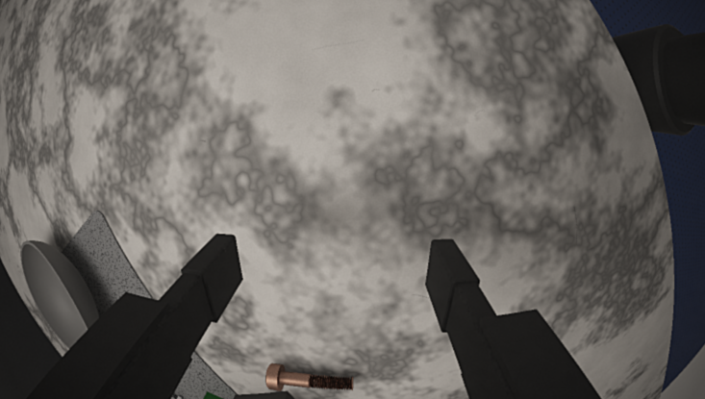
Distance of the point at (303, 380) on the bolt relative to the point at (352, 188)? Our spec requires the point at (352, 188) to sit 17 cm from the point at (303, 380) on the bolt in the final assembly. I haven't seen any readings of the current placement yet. Just about 15.1 cm.
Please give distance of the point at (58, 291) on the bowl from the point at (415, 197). Around 41.4 cm, point to point.
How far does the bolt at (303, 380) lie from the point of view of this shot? That's 18.8 cm.
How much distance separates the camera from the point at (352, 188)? Somewhere near 16.1 cm.
